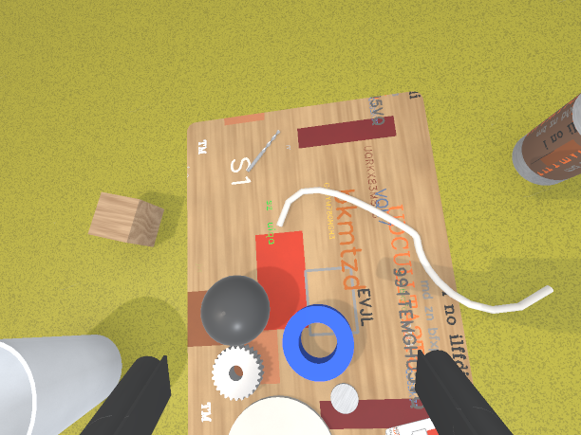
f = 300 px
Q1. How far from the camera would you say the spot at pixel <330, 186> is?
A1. 29.1 cm

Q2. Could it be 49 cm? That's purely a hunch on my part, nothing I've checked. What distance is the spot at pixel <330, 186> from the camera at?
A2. 29.1 cm

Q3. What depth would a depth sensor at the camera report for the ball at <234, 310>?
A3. 22.6 cm

